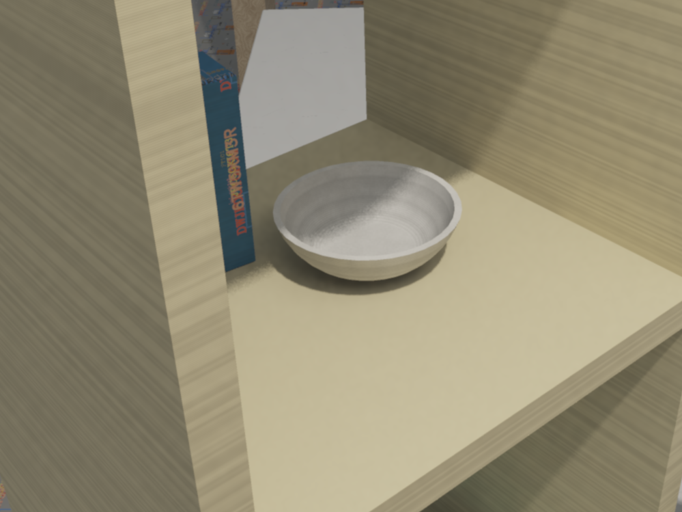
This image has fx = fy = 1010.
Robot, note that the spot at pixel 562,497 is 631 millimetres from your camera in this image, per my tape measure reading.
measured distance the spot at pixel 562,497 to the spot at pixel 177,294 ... 430 millimetres.
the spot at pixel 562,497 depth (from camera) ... 631 millimetres.
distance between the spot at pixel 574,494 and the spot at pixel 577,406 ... 69 millimetres.
